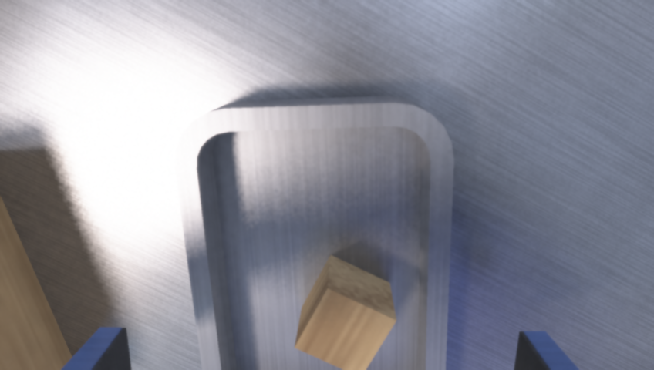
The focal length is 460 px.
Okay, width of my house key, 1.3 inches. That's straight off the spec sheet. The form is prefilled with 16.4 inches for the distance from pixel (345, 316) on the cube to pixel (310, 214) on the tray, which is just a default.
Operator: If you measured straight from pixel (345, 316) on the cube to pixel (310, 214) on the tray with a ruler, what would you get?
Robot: 1.2 inches.
